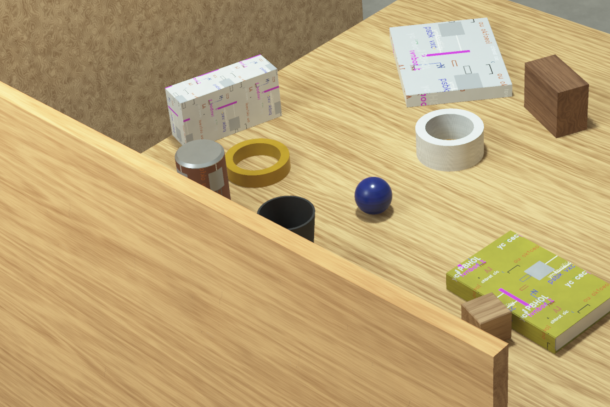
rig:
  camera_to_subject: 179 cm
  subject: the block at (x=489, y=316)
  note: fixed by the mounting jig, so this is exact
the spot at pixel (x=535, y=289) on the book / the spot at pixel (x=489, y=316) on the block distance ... 10 cm
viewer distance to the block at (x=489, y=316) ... 179 cm
